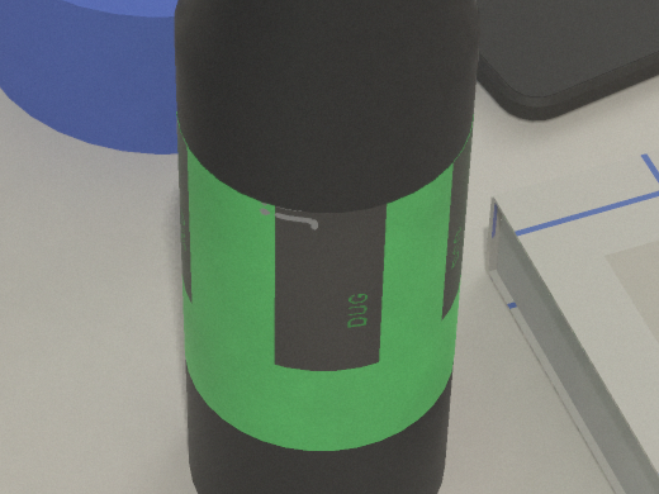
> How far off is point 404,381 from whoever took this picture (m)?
0.575
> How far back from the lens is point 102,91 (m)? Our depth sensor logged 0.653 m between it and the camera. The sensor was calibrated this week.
0.653
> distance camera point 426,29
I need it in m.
0.486
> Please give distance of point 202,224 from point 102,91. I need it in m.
0.137
